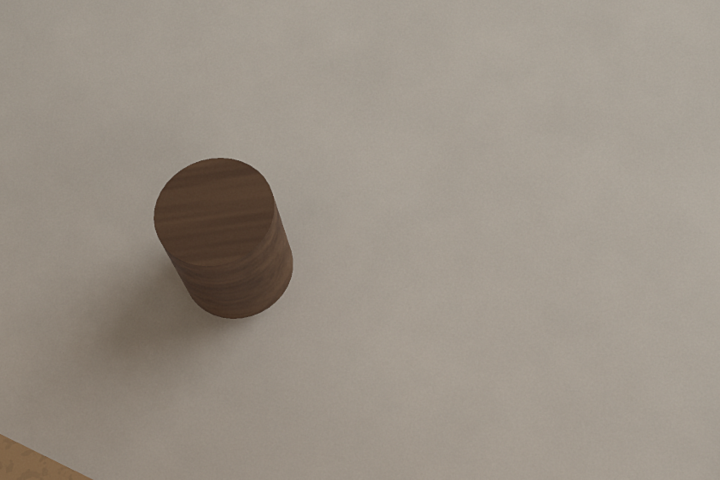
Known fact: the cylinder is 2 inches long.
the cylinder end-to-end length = 2 inches
